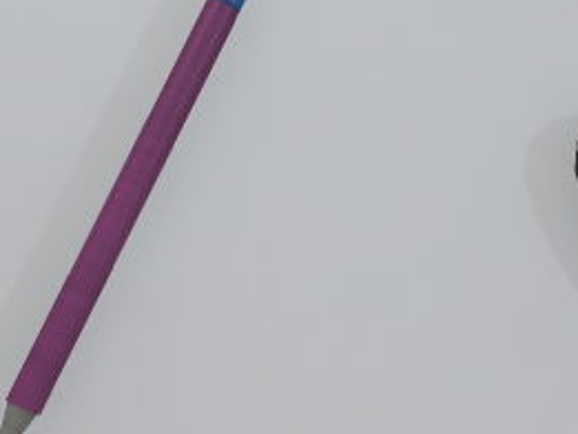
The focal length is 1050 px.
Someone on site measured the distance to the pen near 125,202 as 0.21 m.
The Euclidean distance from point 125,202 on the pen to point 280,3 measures 0.05 m.
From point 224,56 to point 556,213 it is 0.08 m.
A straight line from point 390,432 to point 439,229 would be 0.04 m long.
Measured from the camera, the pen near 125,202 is 0.21 m away.
